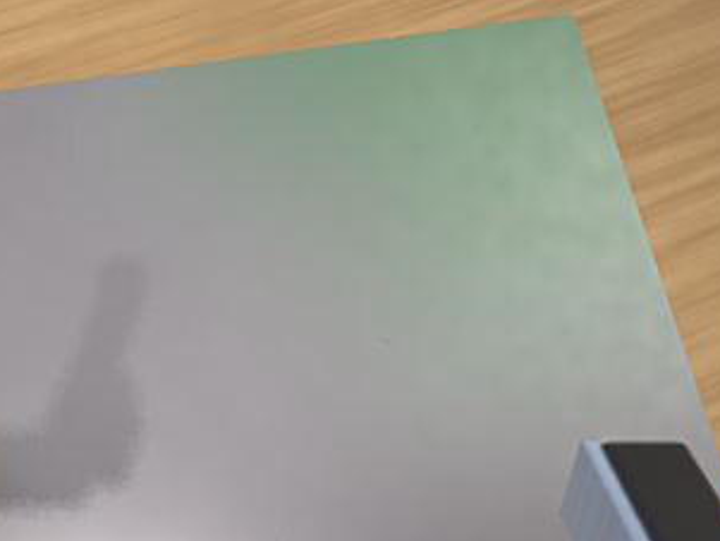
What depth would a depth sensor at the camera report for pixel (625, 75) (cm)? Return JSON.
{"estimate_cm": 45.1}
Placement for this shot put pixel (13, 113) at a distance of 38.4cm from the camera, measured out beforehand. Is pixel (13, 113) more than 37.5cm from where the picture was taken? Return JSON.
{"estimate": true}
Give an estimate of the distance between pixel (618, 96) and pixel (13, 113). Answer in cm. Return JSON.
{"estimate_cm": 26.4}
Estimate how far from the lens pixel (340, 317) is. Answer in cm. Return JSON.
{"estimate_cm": 41.1}
